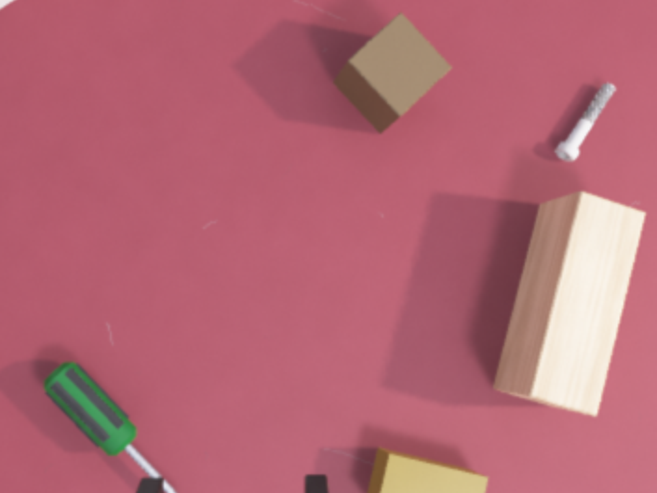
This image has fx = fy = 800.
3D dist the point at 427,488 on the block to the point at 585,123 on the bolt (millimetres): 237
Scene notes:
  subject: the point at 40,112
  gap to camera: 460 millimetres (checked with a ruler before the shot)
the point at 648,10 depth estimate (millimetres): 547
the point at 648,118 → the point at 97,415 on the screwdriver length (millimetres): 396
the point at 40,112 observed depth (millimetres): 460
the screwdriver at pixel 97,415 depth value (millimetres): 429
